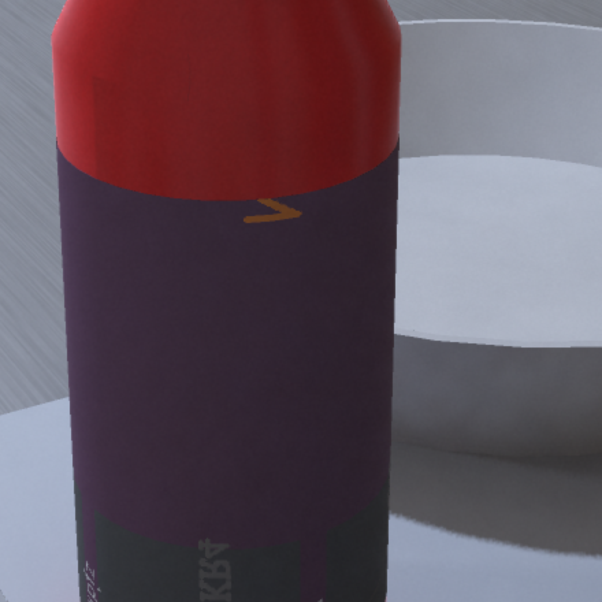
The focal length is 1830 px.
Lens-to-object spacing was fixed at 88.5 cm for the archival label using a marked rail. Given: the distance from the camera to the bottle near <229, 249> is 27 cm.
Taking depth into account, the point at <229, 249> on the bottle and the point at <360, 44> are 3.6 cm apart.
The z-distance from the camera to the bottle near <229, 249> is 27 cm.
